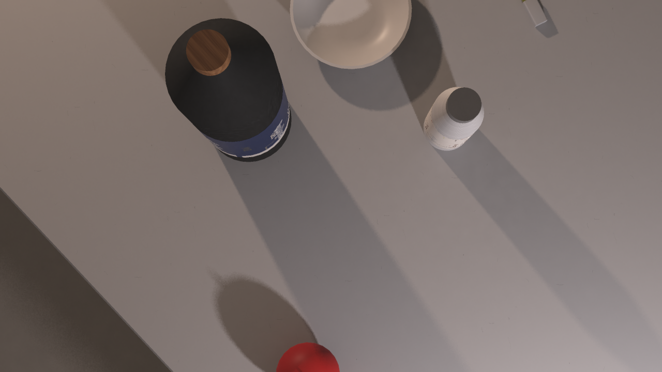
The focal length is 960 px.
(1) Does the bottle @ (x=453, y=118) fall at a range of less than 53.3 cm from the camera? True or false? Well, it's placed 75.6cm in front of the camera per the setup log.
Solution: false
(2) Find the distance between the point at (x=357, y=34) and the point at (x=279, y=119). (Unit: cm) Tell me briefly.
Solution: 15.7 cm
